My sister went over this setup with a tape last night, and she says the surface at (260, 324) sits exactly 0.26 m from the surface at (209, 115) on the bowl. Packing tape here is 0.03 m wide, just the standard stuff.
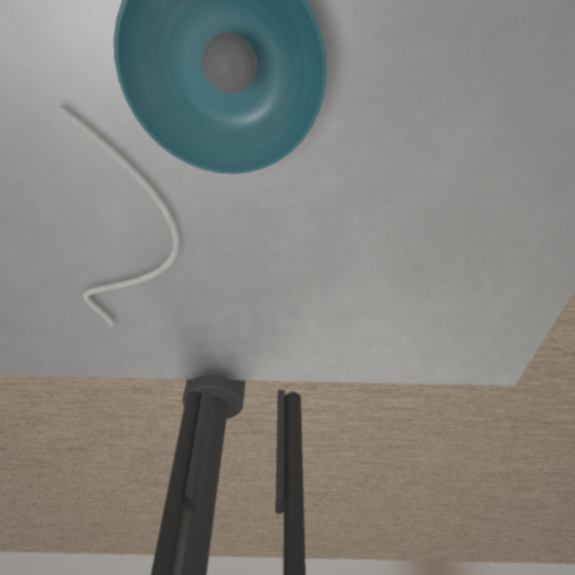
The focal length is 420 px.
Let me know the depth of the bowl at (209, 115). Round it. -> roughly 0.35 m
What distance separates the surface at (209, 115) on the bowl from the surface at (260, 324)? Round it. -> 0.26 m
